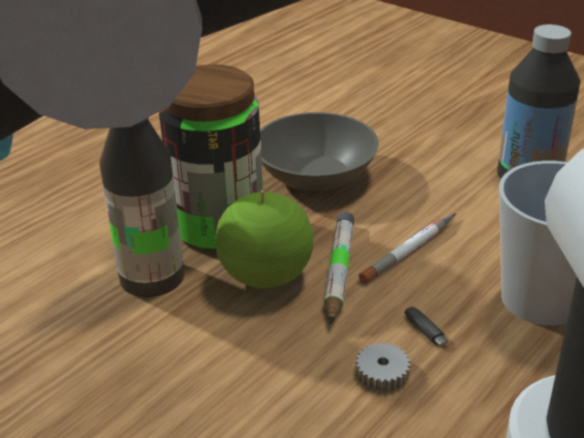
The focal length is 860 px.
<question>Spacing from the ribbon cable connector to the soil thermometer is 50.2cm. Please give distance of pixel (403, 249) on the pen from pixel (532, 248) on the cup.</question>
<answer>13.2cm.</answer>
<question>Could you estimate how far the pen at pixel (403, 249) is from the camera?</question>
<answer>70.8cm.</answer>
